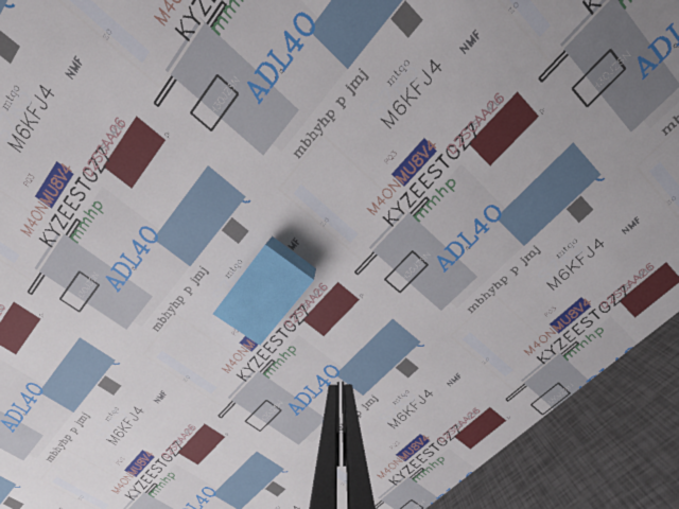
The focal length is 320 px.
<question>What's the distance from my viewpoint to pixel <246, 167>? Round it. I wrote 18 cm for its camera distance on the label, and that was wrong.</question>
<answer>19 cm</answer>
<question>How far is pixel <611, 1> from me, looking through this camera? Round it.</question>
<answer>17 cm</answer>
